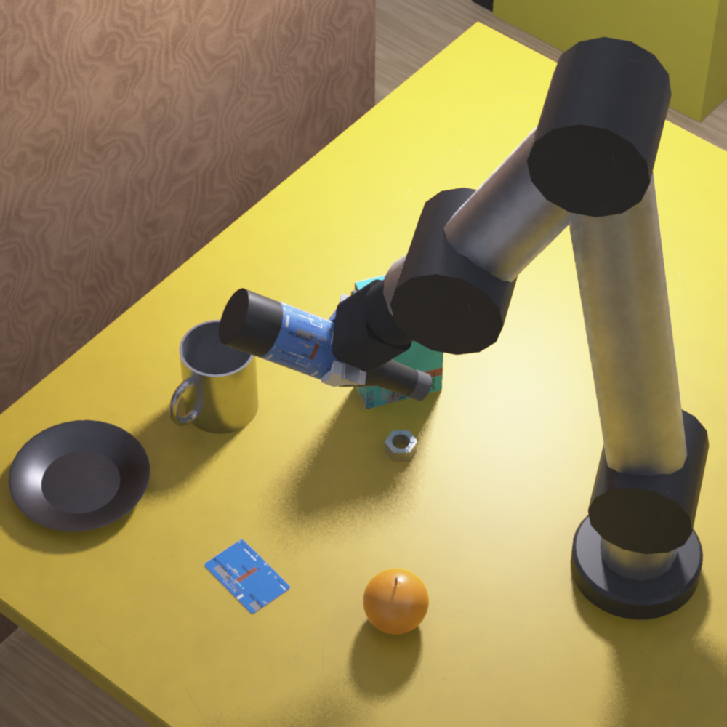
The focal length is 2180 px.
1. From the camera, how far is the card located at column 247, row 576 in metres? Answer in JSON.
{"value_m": 2.37}
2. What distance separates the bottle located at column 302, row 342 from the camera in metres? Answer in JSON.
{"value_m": 2.19}
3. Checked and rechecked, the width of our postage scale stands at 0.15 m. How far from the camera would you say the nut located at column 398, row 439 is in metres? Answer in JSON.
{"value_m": 2.48}
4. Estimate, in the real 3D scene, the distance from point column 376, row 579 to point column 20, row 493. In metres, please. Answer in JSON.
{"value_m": 0.42}
